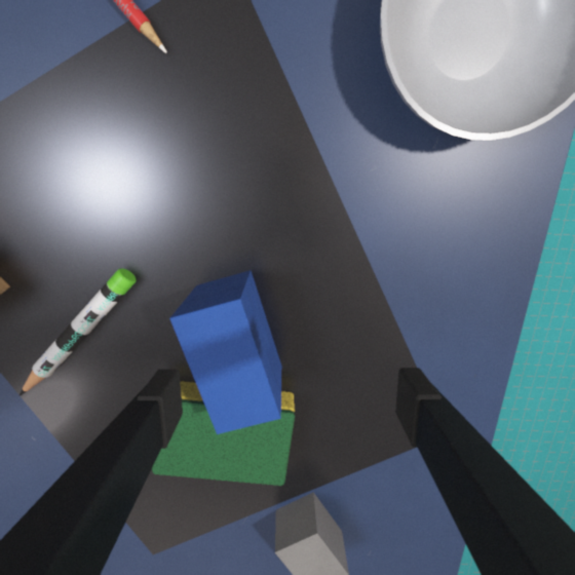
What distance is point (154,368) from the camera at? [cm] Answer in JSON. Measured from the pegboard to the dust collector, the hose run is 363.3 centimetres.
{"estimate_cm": 30.8}
